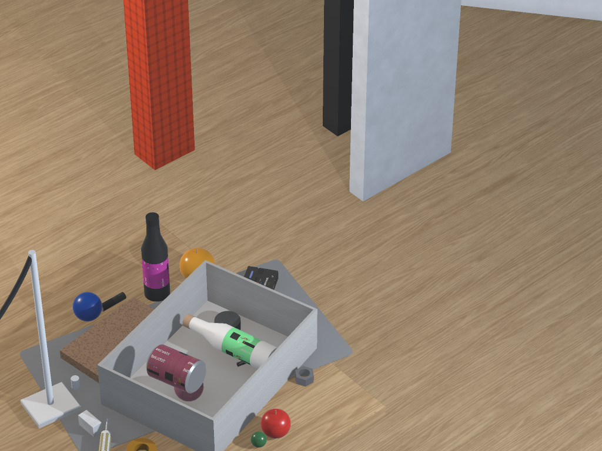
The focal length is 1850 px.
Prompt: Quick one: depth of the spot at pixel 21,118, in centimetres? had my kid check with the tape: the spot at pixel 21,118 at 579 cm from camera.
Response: 579 centimetres

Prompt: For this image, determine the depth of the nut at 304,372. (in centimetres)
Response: 406 centimetres

